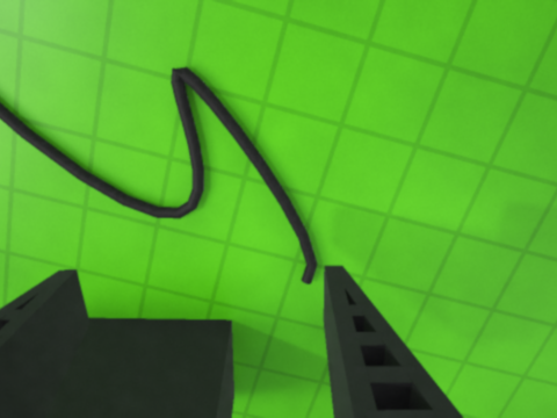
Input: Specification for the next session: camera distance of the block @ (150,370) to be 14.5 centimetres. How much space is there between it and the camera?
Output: 18.9 centimetres
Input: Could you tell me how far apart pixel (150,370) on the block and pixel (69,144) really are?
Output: 9.9 centimetres
